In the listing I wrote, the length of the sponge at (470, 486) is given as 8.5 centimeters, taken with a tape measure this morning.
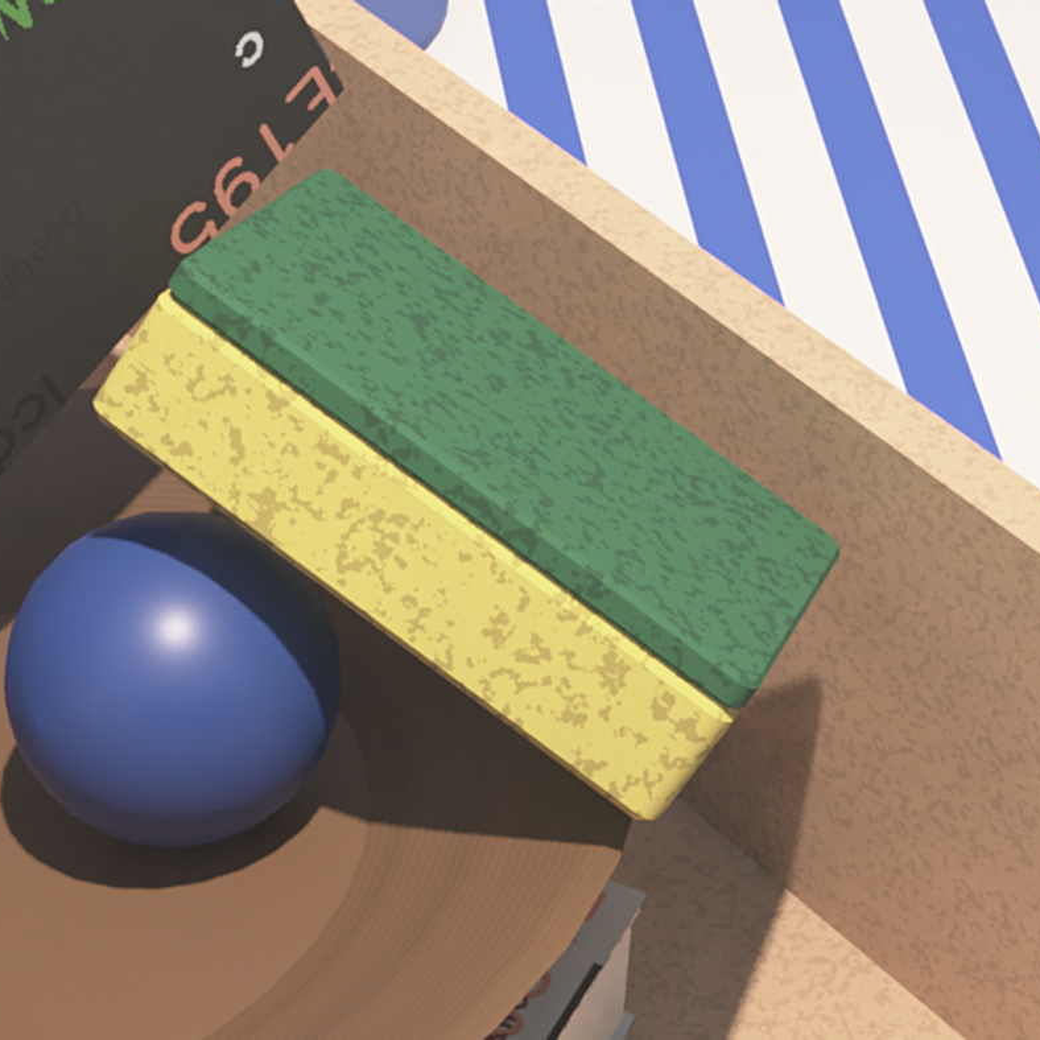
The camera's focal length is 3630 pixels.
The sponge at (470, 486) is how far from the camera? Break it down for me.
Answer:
Real size ≈ 8.5 cm (as stated)
Edges: (179, 267), (754, 693)
Apparent size = √((754 - 179)² + (693 - 267)²) = 716 px
Distance from the camera = focal length × real size / apparent size = 3630 × 8.5 / 716 = 43.1 cm
